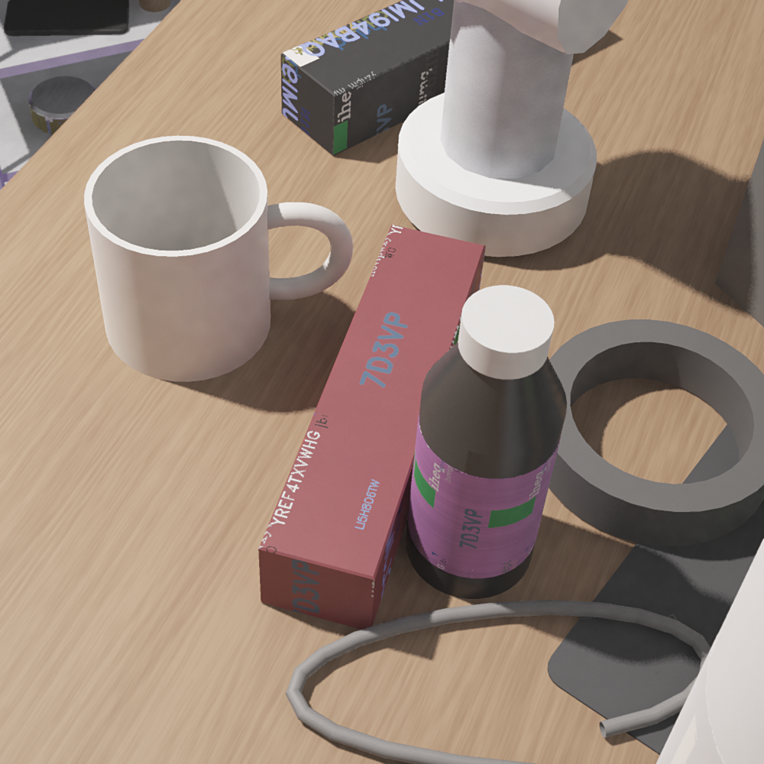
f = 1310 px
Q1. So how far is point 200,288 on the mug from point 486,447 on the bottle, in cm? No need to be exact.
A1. 16 cm

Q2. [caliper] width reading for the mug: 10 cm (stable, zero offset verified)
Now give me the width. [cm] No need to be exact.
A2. 10 cm

